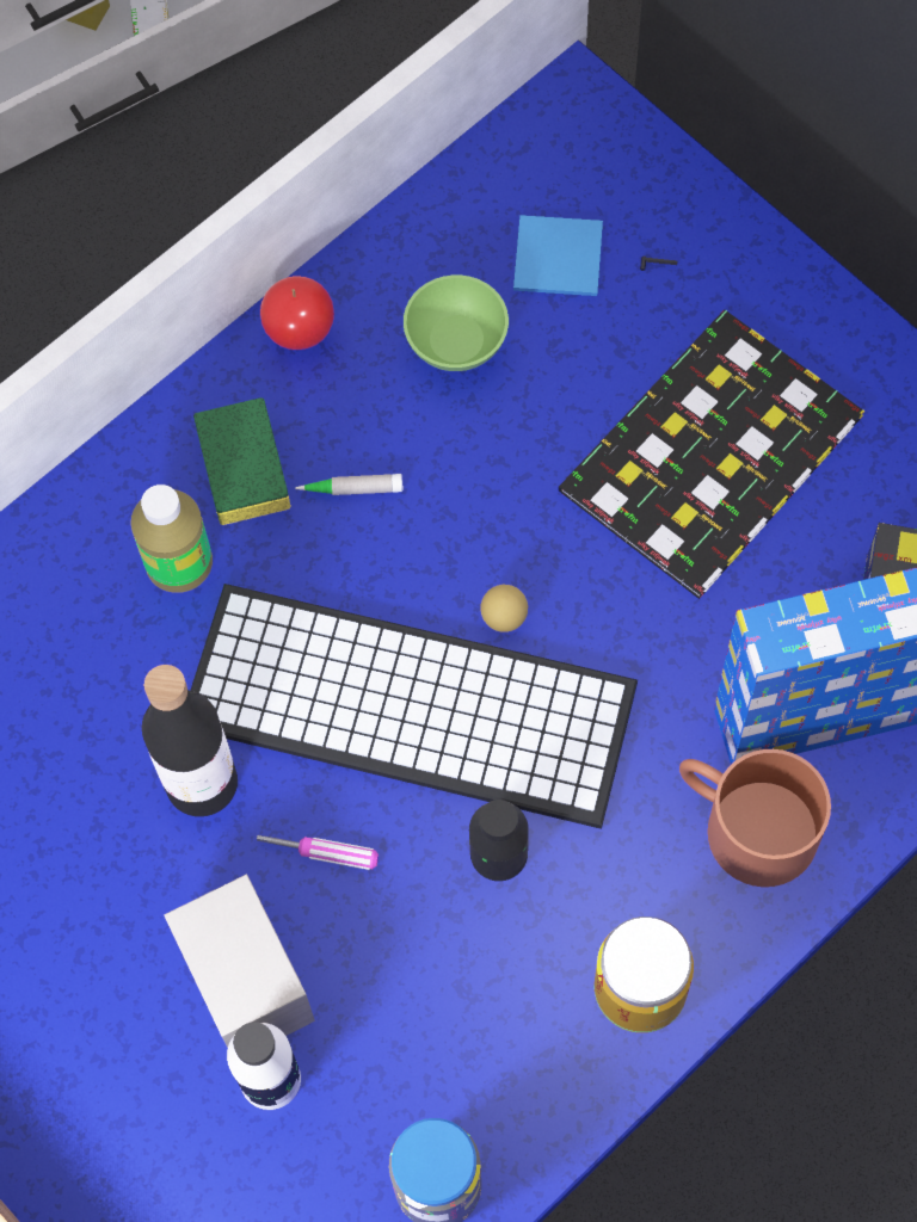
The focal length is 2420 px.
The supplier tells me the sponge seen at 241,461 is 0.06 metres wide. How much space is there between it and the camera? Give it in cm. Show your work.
Real size = 6.0 cm (your figure)
Edge pixels: (207, 469), (277, 452)
Apparent size = sqrt((277 - 207)^2 + (469 - 452)^2) = 72 px
Depth = focal length * real size / apparent size = 2420 * 6.0 / 72 = 201.7 cm
